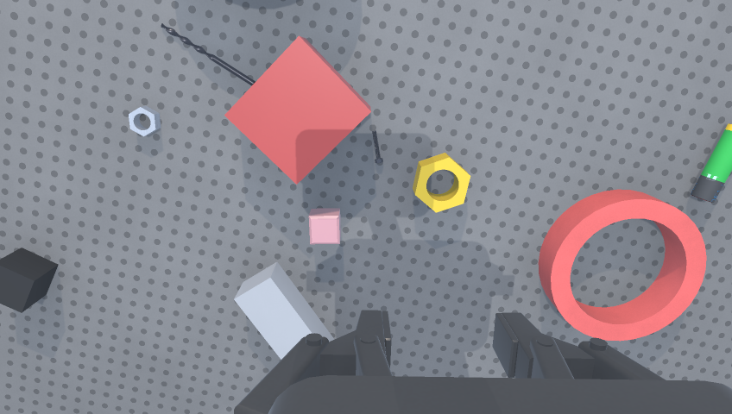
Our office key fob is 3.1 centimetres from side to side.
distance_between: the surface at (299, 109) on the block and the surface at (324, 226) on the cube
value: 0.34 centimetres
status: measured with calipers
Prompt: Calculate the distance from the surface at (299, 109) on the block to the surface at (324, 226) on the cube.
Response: 0.34 centimetres can't be right. It looks like about 7.8 centimetres.

